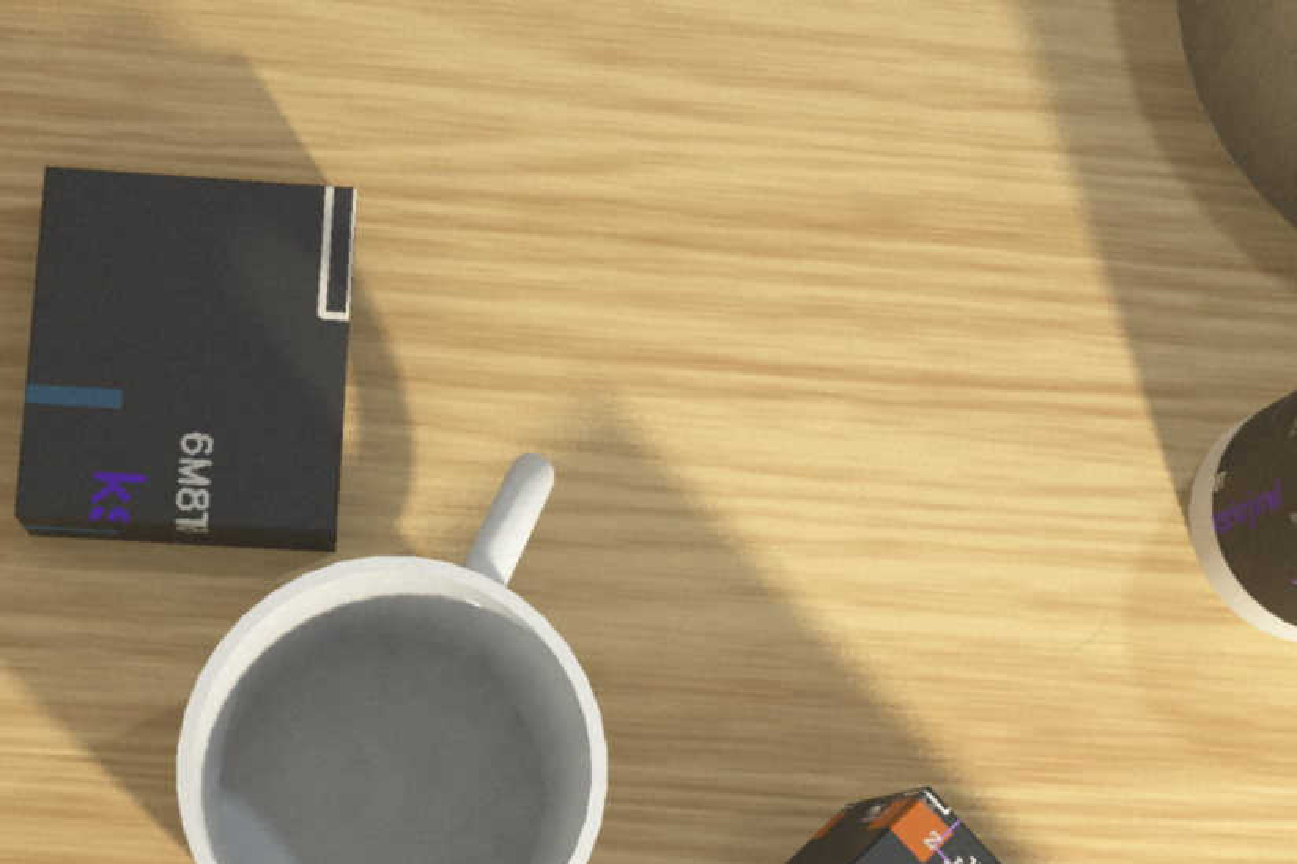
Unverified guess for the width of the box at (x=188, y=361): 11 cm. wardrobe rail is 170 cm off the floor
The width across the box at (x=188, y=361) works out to 7 cm.
